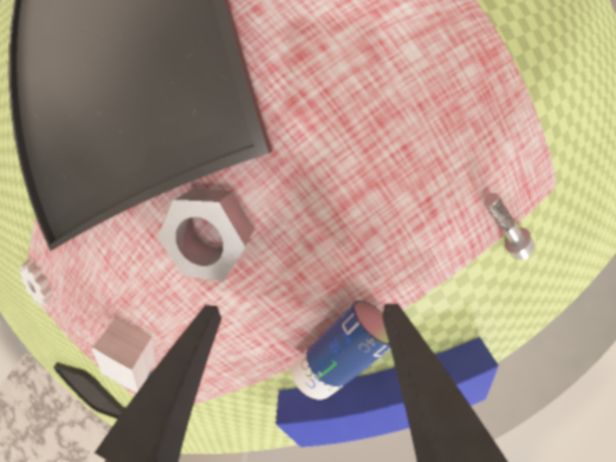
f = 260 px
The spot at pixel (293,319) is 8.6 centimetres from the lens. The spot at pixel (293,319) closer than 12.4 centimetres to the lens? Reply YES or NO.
YES
